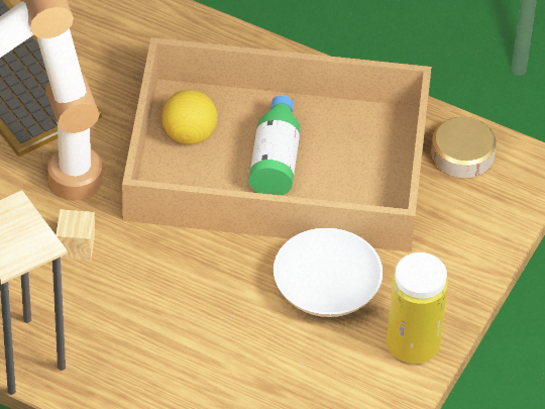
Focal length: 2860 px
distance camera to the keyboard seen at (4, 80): 3.88m
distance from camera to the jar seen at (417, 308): 3.52m
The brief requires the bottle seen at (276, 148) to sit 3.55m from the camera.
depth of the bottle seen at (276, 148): 3.75m
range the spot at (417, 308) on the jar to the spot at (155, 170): 0.47m
